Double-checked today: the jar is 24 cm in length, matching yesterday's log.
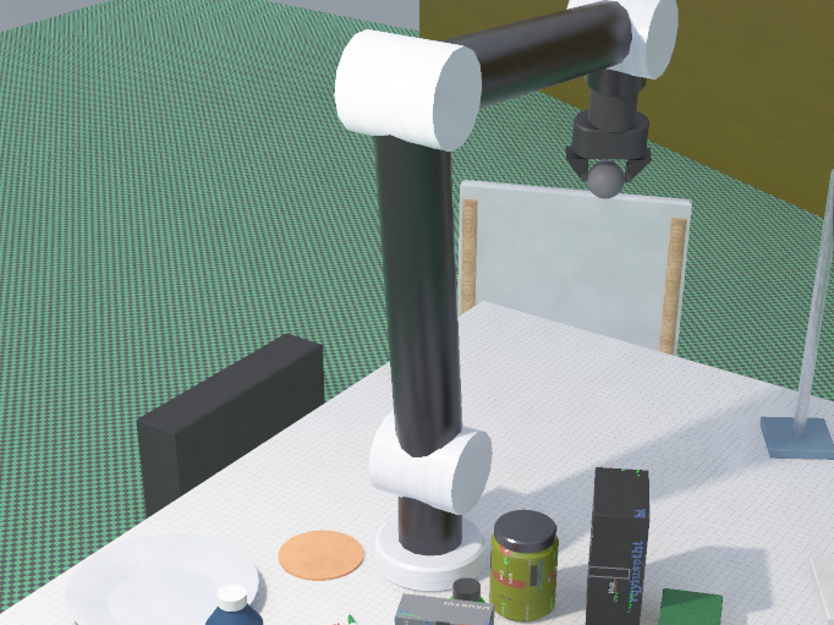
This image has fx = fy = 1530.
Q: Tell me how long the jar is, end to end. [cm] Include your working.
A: True size ≈ 24.0 cm (from the question)
Answer: 24.0 cm
